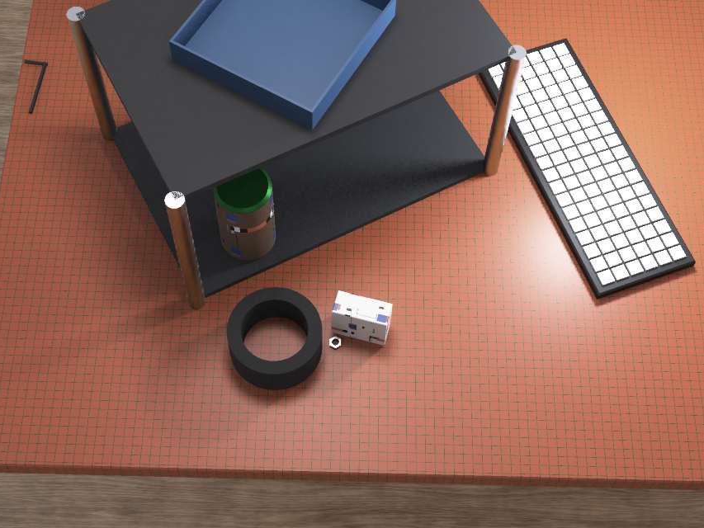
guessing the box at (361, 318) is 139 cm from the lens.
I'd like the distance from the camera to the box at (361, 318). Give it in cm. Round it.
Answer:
134 cm.
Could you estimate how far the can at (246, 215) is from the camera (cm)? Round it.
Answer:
132 cm.
